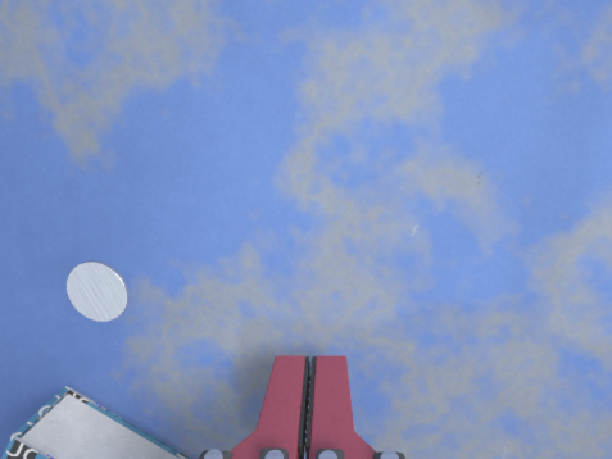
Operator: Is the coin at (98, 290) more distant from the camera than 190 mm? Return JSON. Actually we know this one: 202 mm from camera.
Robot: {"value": true}
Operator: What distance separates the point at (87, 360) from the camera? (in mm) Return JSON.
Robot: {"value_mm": 216}
